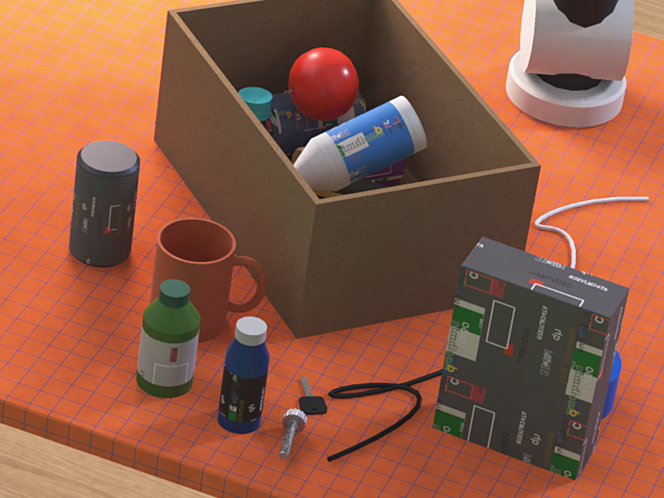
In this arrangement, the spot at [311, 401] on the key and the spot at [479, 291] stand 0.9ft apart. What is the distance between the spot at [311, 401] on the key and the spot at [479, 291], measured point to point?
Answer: 0.9ft.
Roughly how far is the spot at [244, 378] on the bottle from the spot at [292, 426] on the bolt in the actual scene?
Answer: 0.3ft.
